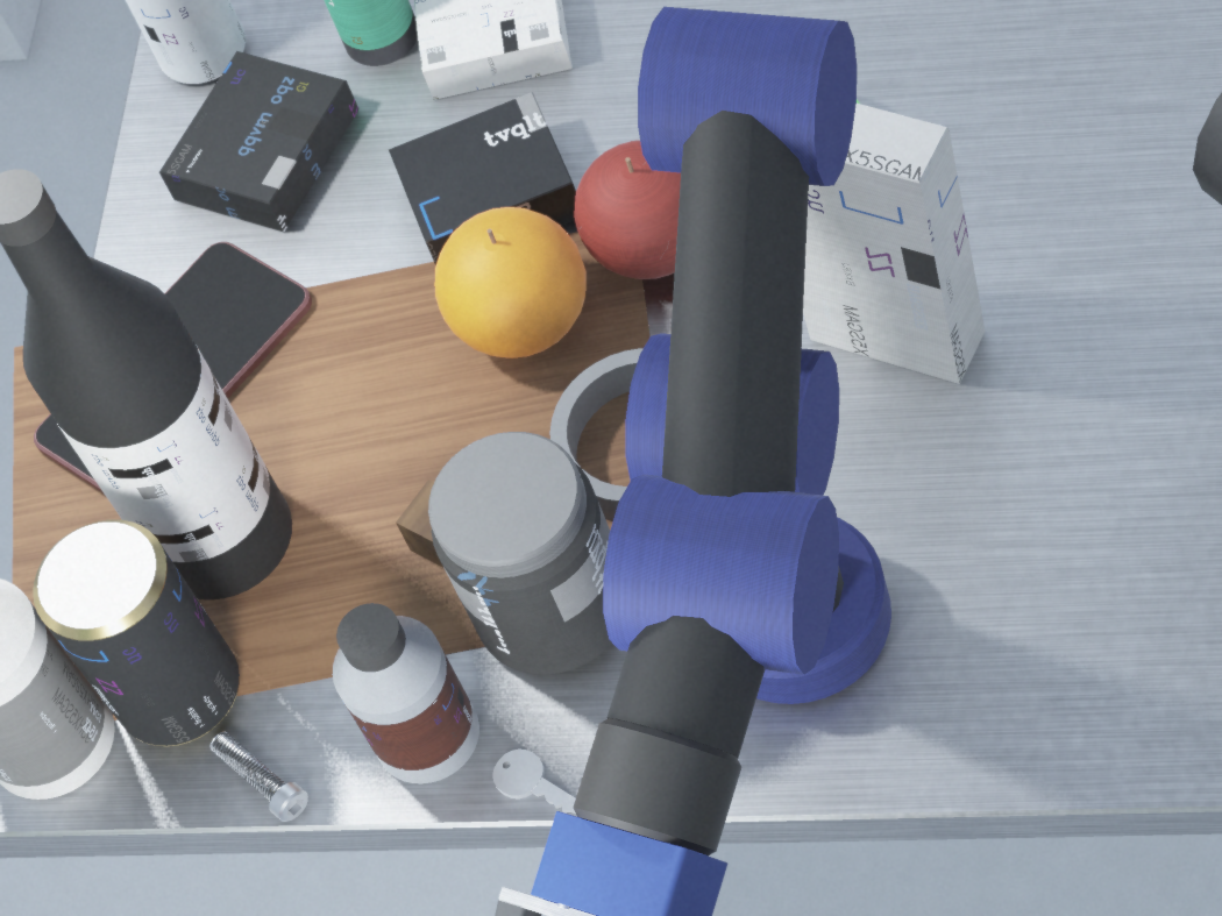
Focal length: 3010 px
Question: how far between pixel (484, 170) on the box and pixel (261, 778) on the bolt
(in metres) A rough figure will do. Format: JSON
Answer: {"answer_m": 0.4}

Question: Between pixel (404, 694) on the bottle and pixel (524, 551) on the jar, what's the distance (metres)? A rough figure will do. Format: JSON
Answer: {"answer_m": 0.1}

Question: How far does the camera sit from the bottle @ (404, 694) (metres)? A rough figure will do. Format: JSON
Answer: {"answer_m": 1.4}

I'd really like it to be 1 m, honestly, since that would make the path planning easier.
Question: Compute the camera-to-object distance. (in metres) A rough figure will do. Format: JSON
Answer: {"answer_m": 1.4}

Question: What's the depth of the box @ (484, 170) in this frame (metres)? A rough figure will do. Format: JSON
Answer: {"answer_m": 1.6}

